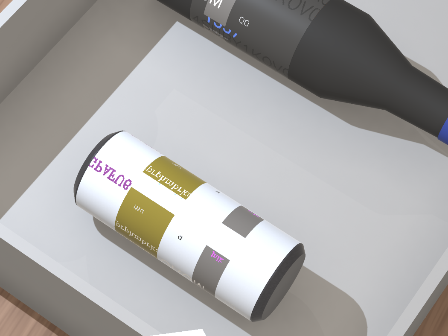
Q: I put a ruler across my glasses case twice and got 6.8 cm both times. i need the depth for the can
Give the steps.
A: Real size ≈ 5.2 cm
Edges: (162, 262), (211, 186)
Size in pixels = √((211 − 162)² + (262 − 186)²) = 90 px
Focal length ≈ 1300 px
Distance from the camera = focal length × real size ÷ size in pixels = 1300 × 5.2 ÷ 90 = 75.1 cm
